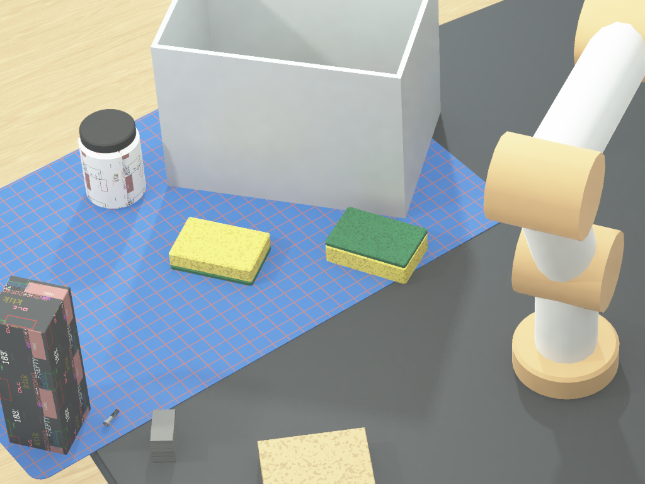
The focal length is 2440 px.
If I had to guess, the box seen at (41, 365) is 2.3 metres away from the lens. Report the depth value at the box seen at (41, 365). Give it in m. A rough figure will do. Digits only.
2.6
